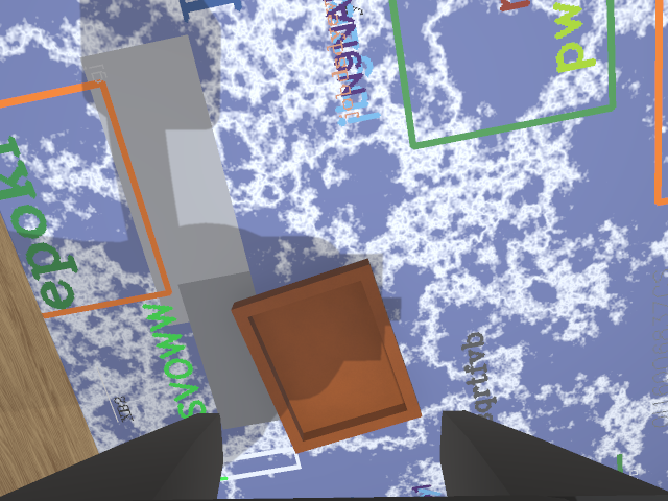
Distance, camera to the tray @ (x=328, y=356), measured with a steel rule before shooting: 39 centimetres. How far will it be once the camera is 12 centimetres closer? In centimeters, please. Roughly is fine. 27
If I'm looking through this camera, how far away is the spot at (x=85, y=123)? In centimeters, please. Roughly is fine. 34
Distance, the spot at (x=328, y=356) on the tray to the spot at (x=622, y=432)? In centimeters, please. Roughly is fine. 25
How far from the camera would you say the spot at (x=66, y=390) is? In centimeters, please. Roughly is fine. 128
